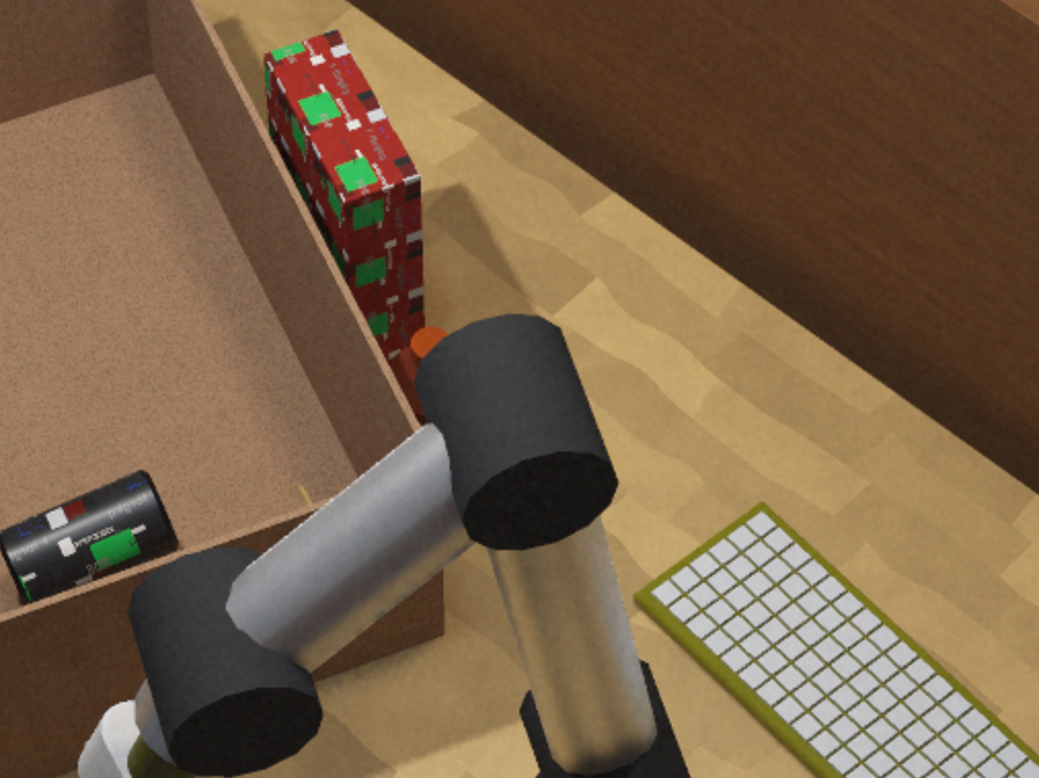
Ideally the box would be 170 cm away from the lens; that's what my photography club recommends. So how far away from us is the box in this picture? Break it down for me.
True size ≈ 22.7 cm
Edge pixels: (288, 46), (424, 308)
Apparent size = sqrt((424 - 288)^2 + (308 - 46)^2) = 295 px
Focal length ≈ 4100 px
Depth = focal length * true size / apparent size = 4100 * 22.7 / 295 = 315.5 cm
